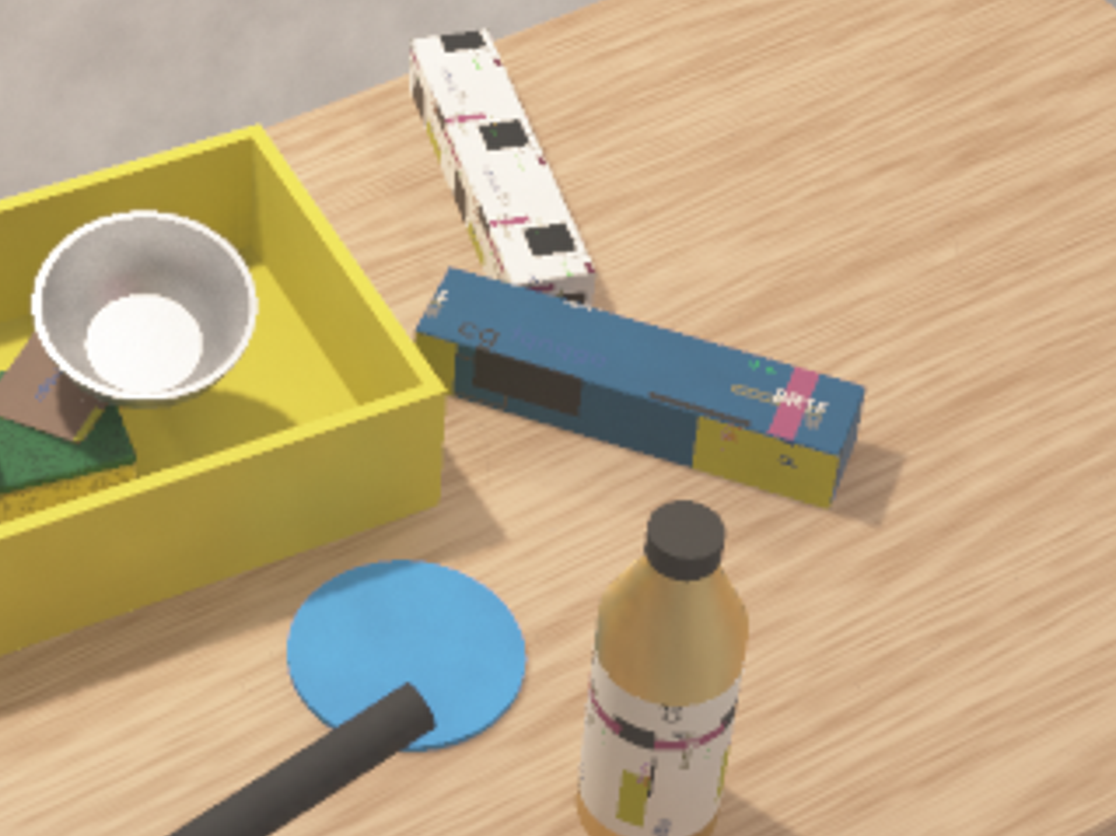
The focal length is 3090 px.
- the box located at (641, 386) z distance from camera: 1.4 meters
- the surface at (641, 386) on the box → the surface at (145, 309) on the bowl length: 0.2 meters
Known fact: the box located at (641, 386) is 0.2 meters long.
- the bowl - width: 0.1 meters
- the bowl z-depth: 1.4 meters
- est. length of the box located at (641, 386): 0.2 meters
